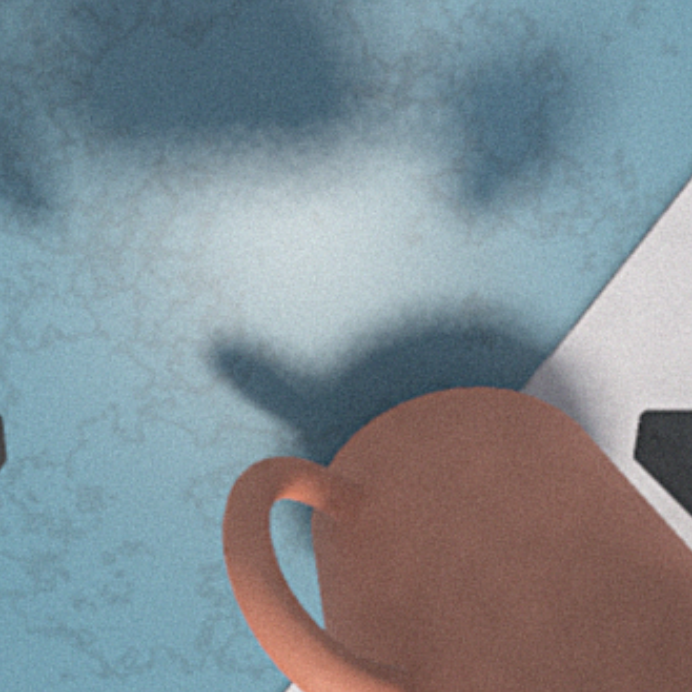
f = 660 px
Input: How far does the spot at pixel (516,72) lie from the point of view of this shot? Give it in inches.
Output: Roughly 6.4 inches
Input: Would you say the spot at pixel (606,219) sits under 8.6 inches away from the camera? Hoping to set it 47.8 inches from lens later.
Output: Yes
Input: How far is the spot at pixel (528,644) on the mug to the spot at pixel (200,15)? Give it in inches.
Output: Roughly 5.6 inches
